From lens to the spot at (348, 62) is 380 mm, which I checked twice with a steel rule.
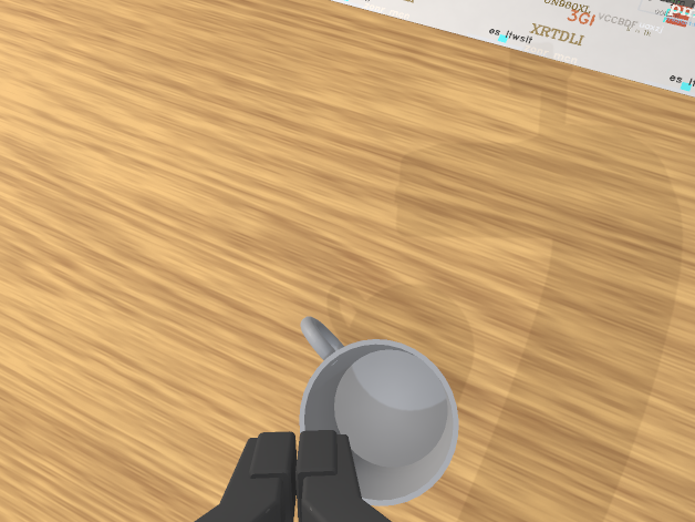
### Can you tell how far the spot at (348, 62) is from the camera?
380 mm

